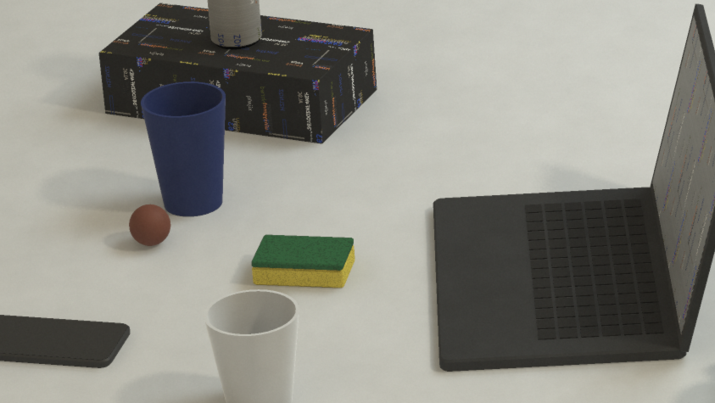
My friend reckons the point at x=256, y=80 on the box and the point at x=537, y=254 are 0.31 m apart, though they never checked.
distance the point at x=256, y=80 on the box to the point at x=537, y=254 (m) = 0.42
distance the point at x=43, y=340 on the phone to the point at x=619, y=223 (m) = 0.55
